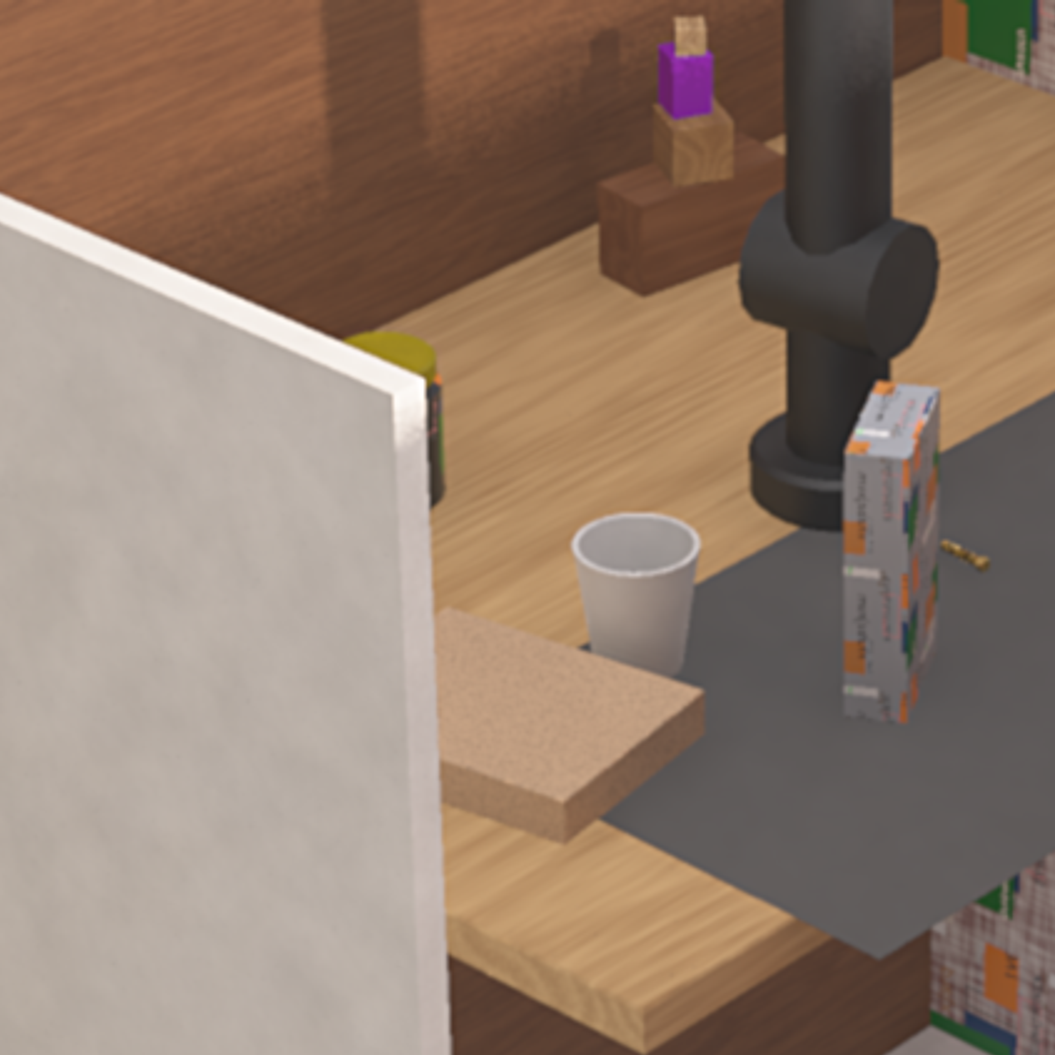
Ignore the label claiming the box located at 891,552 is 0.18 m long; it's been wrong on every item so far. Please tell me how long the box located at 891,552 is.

0.19 m.

